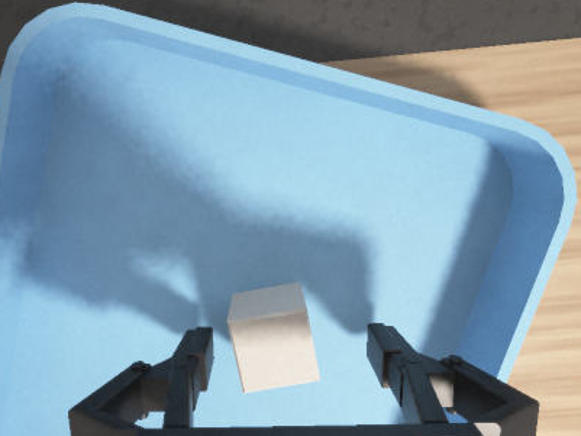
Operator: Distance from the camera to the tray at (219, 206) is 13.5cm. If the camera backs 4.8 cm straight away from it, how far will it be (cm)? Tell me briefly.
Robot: That comes to 18.3 cm.
